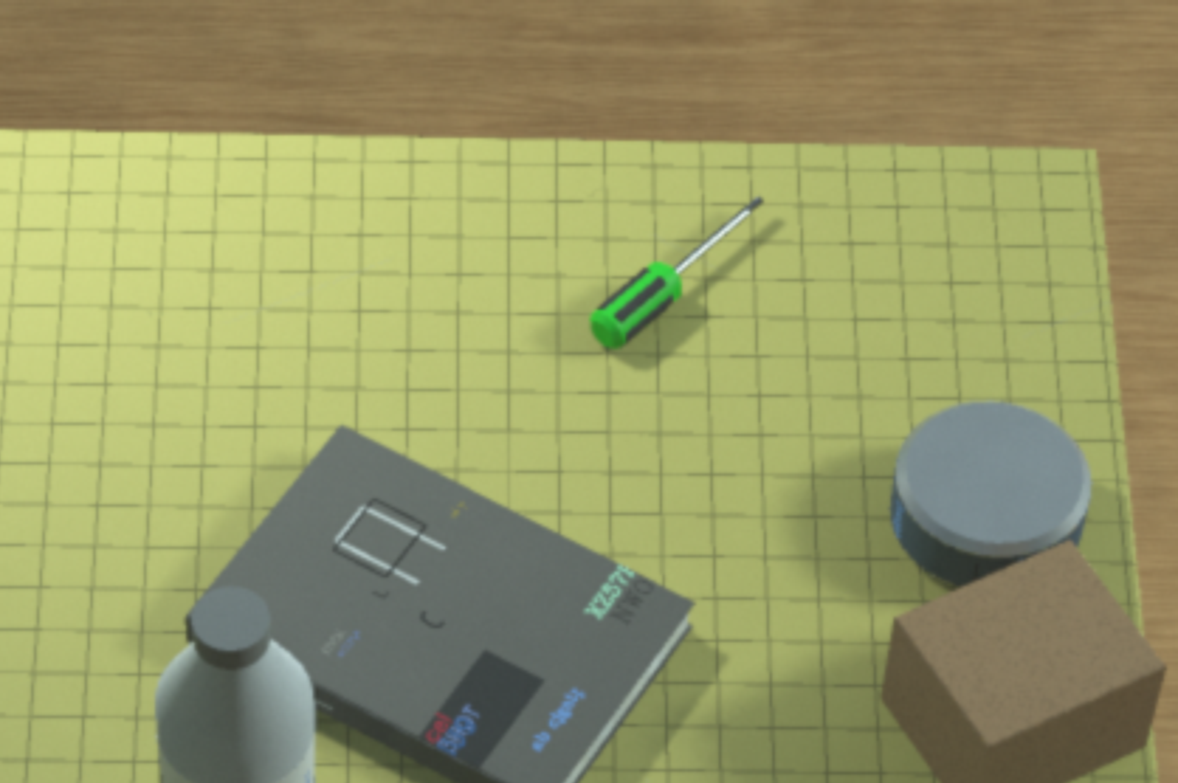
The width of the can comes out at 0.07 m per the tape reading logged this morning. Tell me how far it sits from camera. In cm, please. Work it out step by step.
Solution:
Real span = 7.0 cm, as given
Edges: (892, 520), (1080, 451)
Span in the image = sqrt((1080 - 892)**2 + (520 - 451)**2) = 200 px
Focal length ~ 4500 px
Distance from the camera = focal length * real span / span in the image = 4500 * 7.0 / 200 = 157.5 cm
